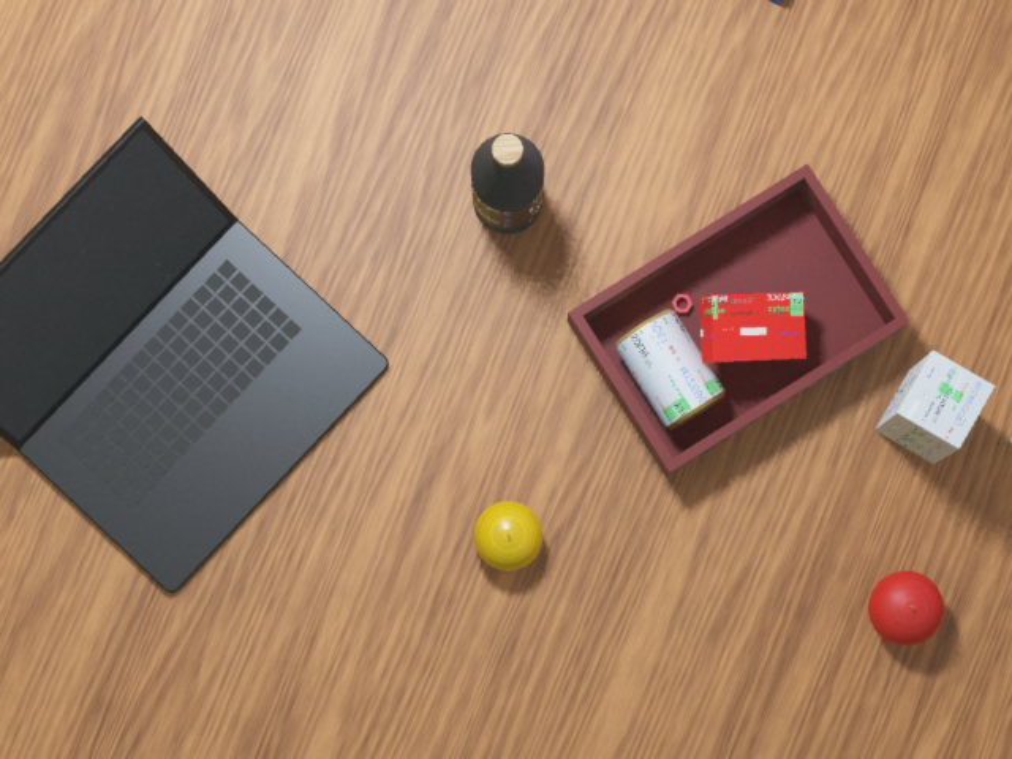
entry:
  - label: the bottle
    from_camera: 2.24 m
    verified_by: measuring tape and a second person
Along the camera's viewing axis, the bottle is 2.24 m out.
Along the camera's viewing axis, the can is 2.34 m out.
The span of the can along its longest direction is 0.08 m.
